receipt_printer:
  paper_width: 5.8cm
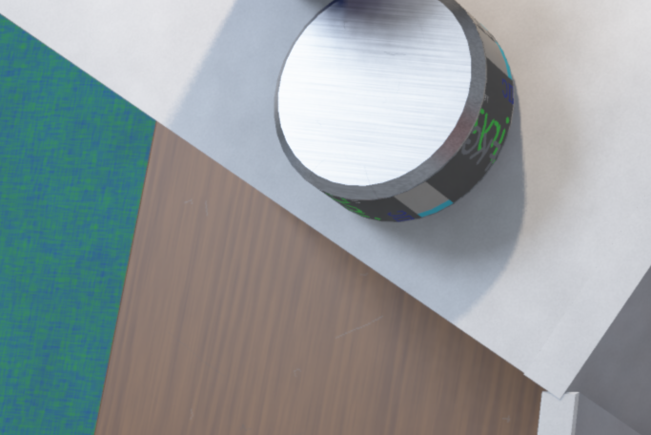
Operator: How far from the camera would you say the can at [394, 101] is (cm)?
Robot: 97.4 centimetres.
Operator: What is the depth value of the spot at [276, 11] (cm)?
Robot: 105.1 centimetres.
